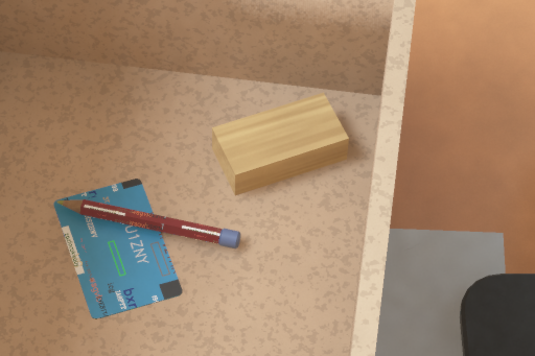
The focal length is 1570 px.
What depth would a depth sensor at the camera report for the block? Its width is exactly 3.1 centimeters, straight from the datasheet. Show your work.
Real span = 3.1 cm, as given
Opposite edges: (269, 110), (291, 176)
Span in pixels = √((291 − 269)² + (176 − 110)²) = 70 px
Distance = focal length × real span ÷ span in pixels = 1570 × 3.1 ÷ 70 = 69.5 cm
